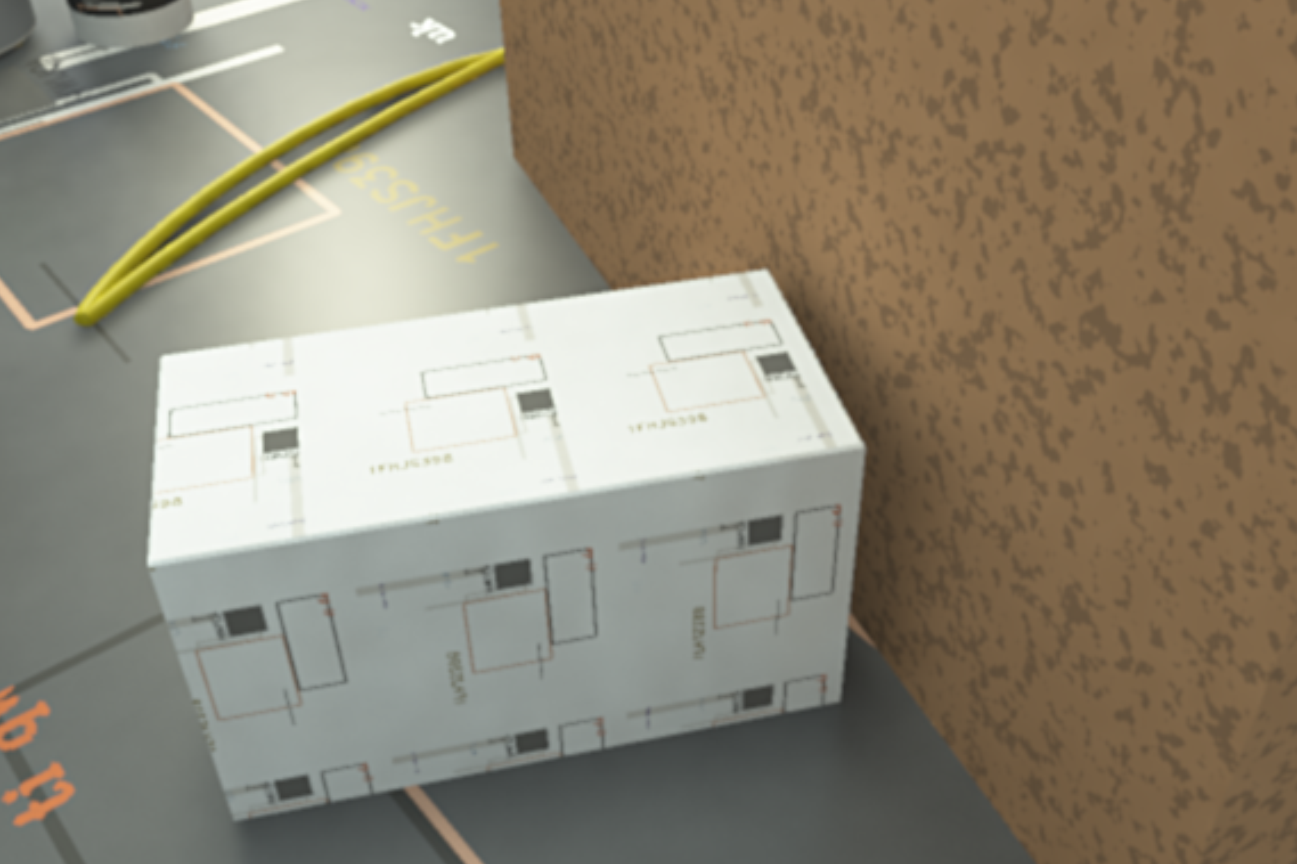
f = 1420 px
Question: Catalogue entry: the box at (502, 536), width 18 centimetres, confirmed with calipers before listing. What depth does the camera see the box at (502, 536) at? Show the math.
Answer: Physical size ≈ 18.0 cm (your figure)
Edges: (159, 596), (862, 462)
Apparent size = √((862 - 159)² + (596 - 462)²) = 716 px
Depth = focal length × physical size / apparent size = 1420 × 18.0 / 716 = 35.7 cm
